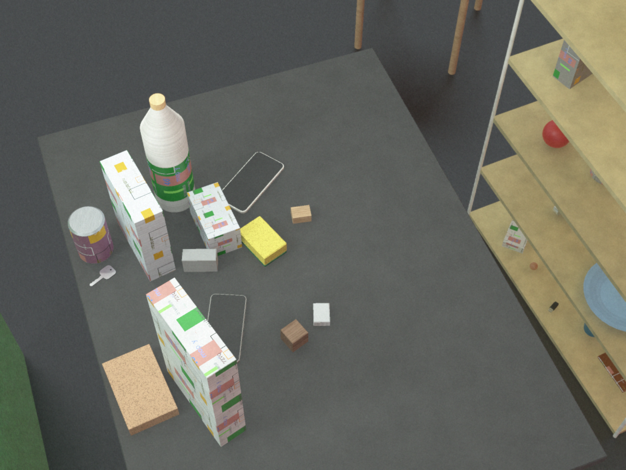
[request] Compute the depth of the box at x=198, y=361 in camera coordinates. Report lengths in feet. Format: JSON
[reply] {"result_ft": 4.8}
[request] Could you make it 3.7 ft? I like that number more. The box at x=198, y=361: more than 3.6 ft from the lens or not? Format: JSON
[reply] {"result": true}
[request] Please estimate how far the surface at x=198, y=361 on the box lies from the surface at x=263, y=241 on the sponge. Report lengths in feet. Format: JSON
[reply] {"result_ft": 1.6}
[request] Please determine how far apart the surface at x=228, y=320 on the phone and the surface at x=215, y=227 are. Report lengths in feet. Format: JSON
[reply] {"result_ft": 0.6}
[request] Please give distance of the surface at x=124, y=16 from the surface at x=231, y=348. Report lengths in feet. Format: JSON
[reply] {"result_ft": 7.4}
